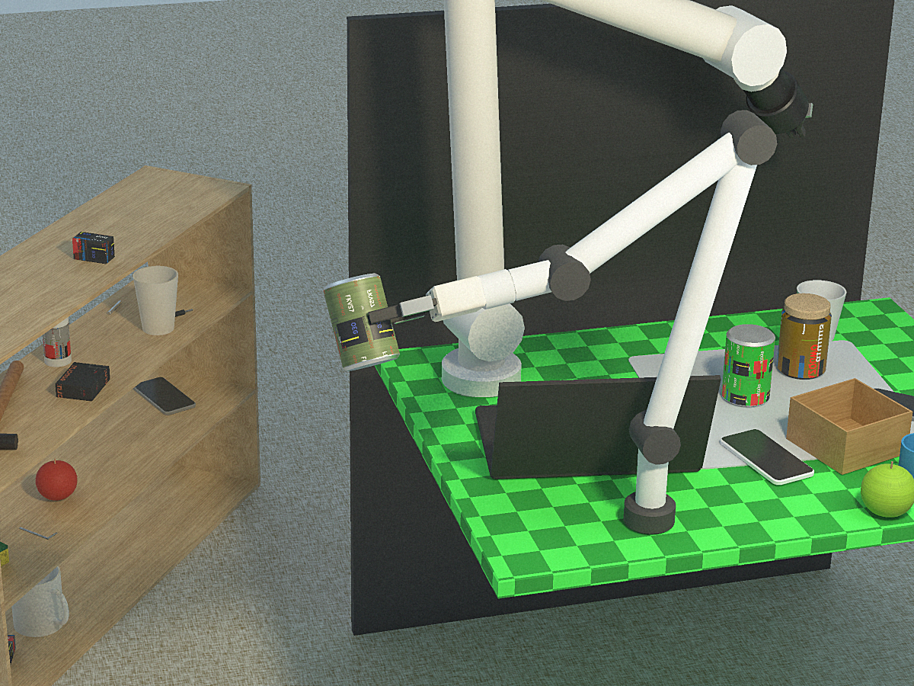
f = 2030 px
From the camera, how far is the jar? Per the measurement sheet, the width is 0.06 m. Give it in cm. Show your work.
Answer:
Actual span = 6.0 cm (your figure)
Edges: (780, 334), (828, 338)
Apparent span = √((828 - 780)² + (338 - 334)²) = 48 px
Distance from the camera = focal length × actual span / apparent span = 2030 × 6.0 / 48 = 253.8 cm
